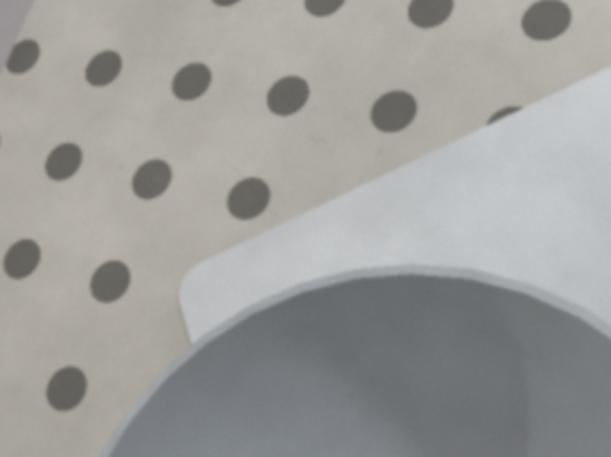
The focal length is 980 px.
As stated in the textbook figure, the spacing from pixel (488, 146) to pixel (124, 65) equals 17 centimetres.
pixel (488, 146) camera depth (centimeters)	36
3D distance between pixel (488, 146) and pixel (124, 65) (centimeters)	17
